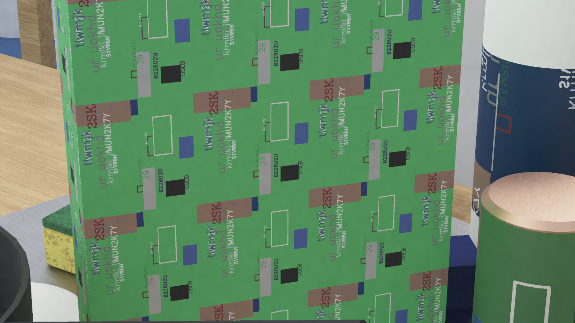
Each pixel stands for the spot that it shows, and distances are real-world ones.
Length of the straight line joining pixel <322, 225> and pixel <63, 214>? Looks like 235mm.
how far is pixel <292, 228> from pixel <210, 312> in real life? Estimated: 64mm.
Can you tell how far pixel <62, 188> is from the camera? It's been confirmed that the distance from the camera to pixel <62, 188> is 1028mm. That's 1028mm.
